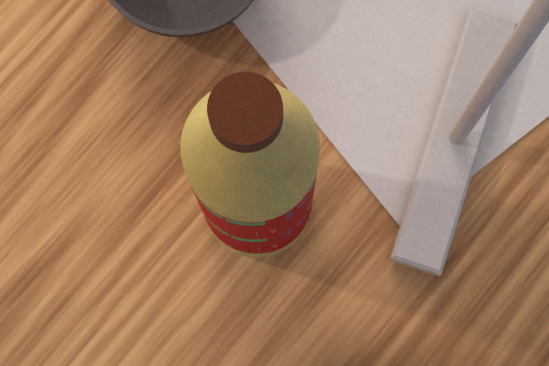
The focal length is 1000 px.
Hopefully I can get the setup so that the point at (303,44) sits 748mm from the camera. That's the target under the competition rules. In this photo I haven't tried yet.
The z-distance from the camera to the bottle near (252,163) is 415mm.
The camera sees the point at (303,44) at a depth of 606mm.
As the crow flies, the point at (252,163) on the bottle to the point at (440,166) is 193mm.
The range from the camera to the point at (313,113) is 597mm.
